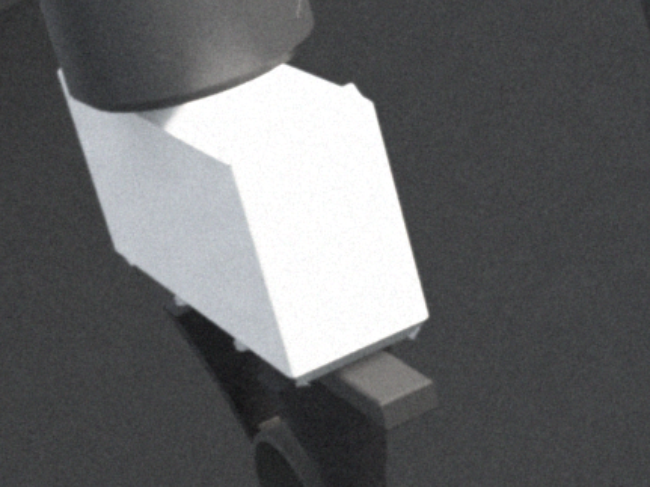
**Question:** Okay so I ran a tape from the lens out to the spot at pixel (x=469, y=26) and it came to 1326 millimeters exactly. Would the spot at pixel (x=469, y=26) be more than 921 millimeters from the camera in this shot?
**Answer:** yes

